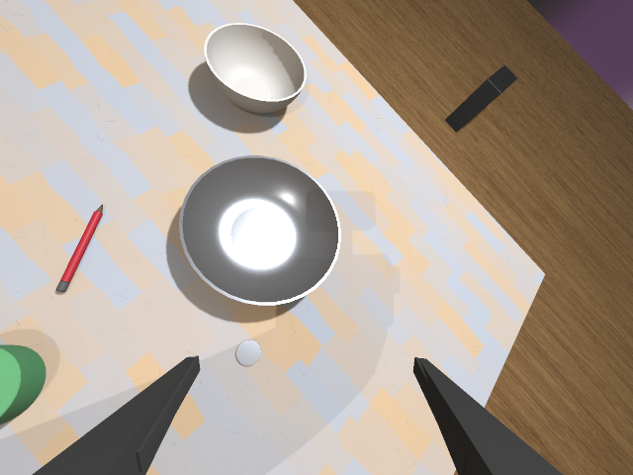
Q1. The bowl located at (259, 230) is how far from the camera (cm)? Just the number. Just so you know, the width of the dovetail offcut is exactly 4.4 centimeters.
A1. 34.2

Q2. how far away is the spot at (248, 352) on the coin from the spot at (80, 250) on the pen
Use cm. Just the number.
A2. 19.2

